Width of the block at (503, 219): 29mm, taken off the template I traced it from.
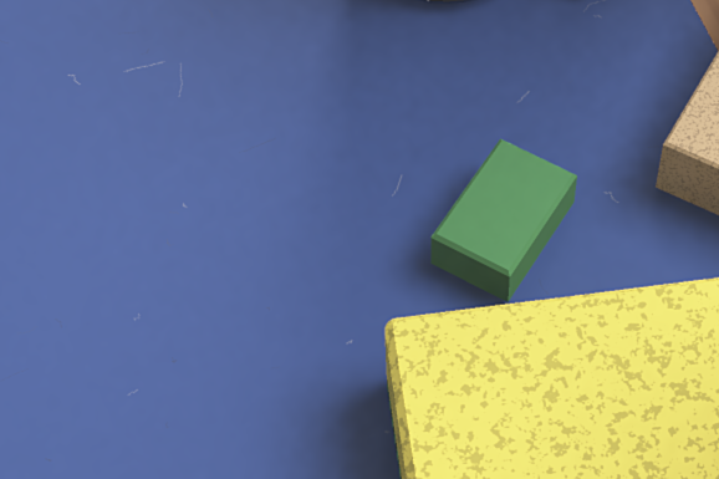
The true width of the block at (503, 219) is 29mm.
